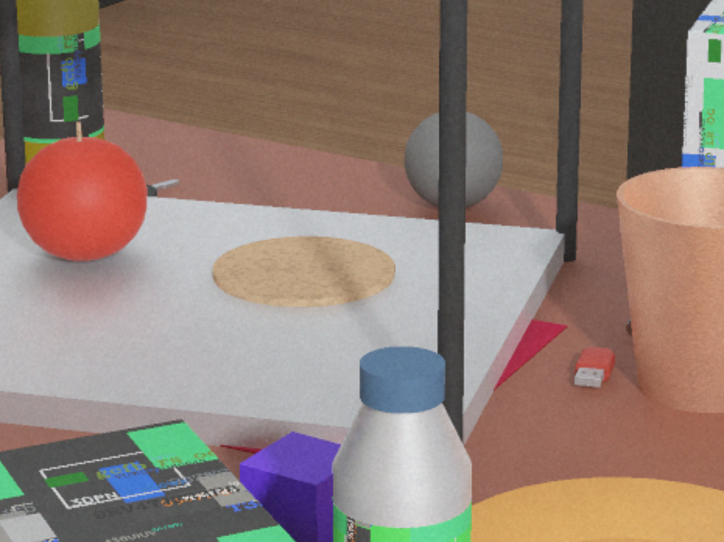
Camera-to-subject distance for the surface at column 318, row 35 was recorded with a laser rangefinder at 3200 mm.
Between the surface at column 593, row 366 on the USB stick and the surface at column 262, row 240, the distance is 172 mm.
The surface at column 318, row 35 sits 3200 mm from the camera.
